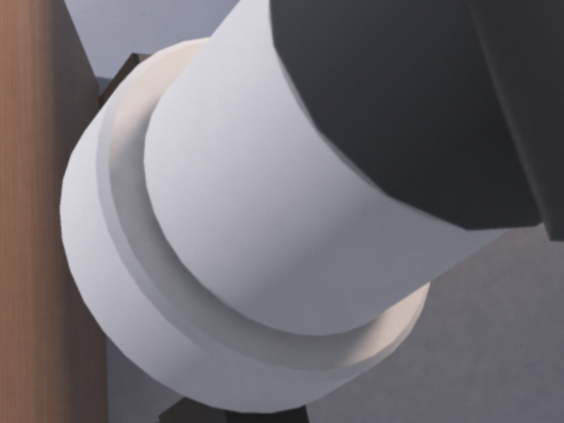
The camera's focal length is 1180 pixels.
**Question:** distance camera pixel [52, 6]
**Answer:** It's roughly 51.2 cm from the lens.

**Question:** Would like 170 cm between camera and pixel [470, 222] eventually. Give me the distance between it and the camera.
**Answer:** Its depth is about 19.1 cm.

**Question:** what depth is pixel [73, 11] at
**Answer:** The camera is 66.3 cm from pixel [73, 11].

